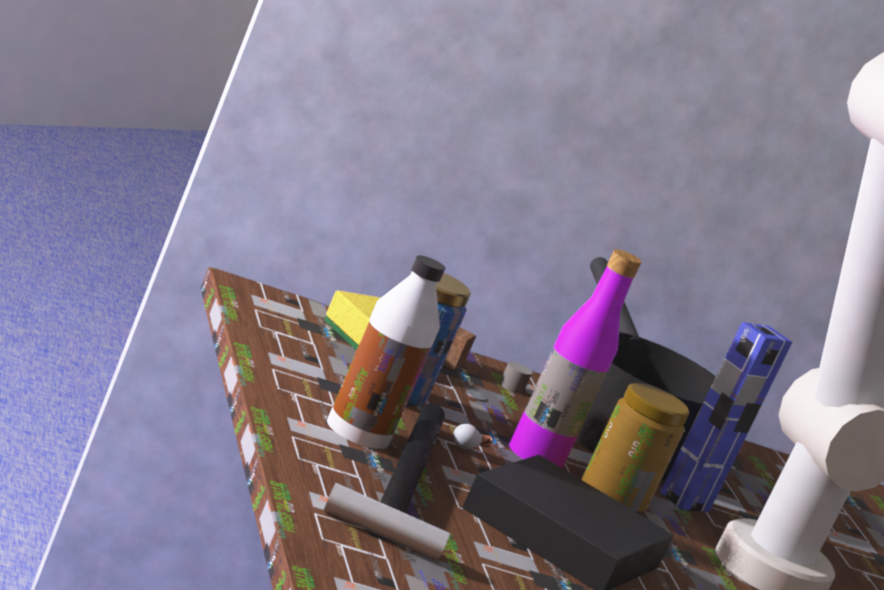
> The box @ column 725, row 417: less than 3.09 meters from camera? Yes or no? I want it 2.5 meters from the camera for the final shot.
Yes
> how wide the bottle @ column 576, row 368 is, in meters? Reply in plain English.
The width of the bottle @ column 576, row 368 is 0.06 meters.
